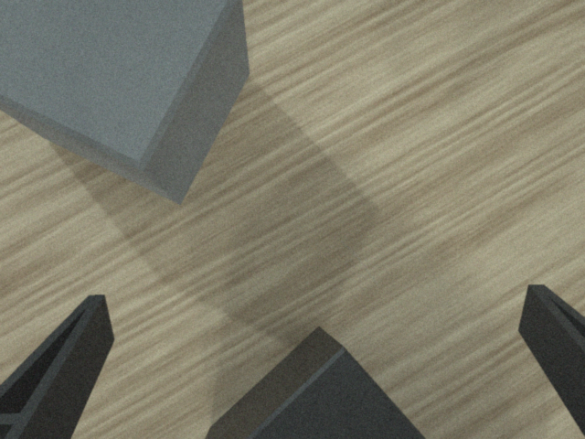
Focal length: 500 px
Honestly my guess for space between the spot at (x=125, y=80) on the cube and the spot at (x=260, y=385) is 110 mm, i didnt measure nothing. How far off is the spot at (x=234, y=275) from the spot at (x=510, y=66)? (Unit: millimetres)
roughly 114mm

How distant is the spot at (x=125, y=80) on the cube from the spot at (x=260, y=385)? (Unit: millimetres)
roughly 87mm

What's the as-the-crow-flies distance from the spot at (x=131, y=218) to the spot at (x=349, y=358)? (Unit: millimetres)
roughly 87mm

